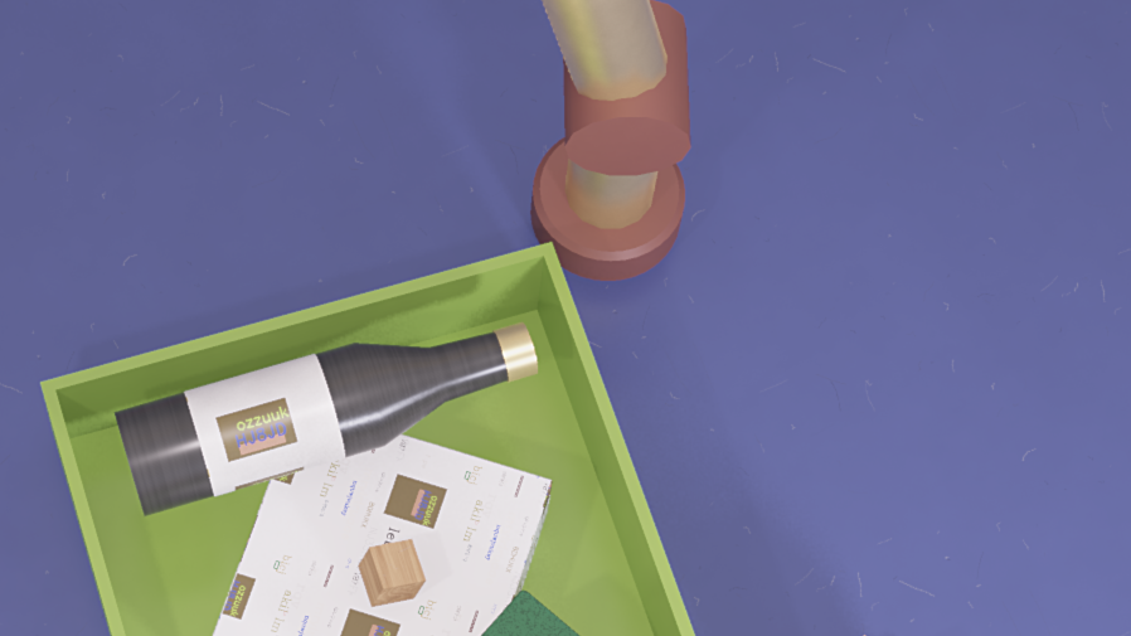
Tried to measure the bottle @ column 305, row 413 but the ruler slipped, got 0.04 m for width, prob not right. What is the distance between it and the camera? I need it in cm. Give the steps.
Real size: about 5.9 cm
Endpoints: (316, 354), (346, 457)
Size in pixels = sqrt((346 - 316)^2 + (457 - 354)^2) = 107 px
Focal length: about 2980 px
Distance = focal length * real size / size in pixels = 2980 * 5.9 / 107 = 164.3 cm
